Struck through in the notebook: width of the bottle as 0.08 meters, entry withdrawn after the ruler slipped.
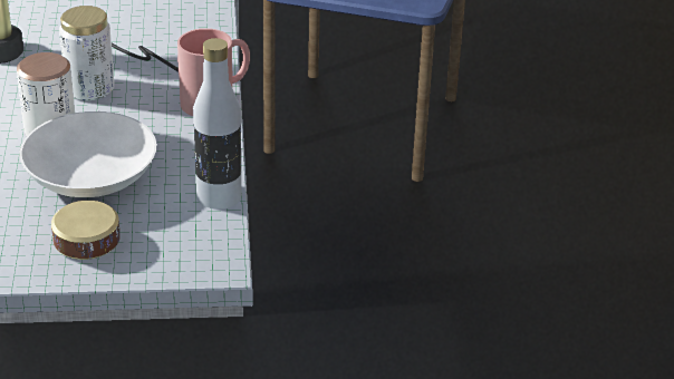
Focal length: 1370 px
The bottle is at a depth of 1.72 meters.
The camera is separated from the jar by 1.96 meters.
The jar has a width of 0.07 meters.
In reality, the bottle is 0.06 meters wide.
